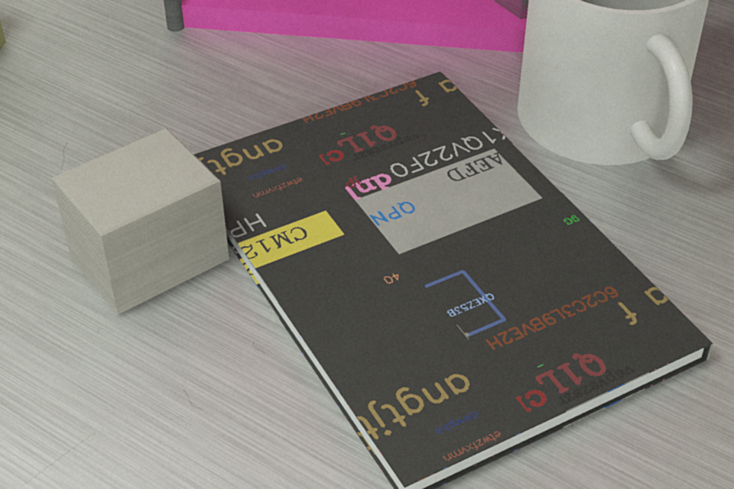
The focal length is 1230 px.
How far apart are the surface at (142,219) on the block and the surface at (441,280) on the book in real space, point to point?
133 millimeters.
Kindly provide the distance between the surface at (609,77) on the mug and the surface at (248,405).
231 millimeters.
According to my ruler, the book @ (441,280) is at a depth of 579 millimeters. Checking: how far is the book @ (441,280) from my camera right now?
579 millimeters.
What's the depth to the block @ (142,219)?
553 millimeters.
